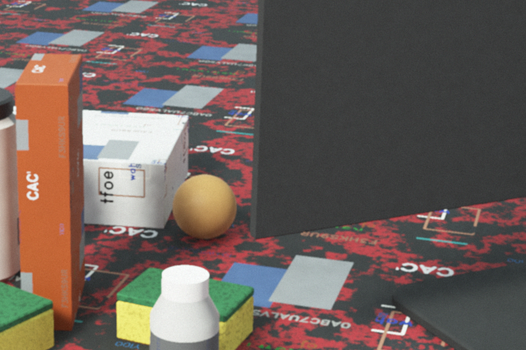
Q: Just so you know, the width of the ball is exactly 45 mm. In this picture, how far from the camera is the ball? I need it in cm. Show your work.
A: True size ≈ 4.5 cm, as given
Edge pixels: (172, 207), (236, 207)
Size in the image = 236 - 172 = 64 px
Focal length ≈ 1260 px
Depth = focal length × true size / size in the image = 1260 × 4.5 / 64 = 88.6 cm
